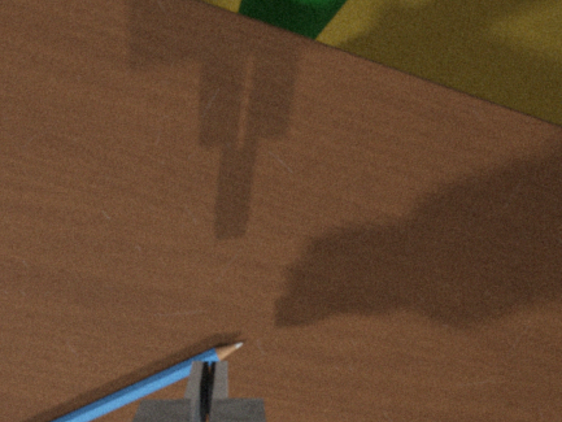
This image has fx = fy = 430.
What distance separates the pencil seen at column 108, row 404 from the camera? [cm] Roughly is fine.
About 18 centimetres.
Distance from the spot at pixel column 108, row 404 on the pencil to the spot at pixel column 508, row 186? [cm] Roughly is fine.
I'd say 22 centimetres.
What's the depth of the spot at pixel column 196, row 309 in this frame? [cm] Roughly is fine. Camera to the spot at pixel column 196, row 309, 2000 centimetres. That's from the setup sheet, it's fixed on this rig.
Roughly 20 centimetres. The 2000 centimetres figure must have the wrong number or unit.
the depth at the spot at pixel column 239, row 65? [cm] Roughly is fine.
It's roughly 20 centimetres from the lens.
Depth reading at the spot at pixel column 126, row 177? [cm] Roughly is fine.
It's 19 centimetres away.
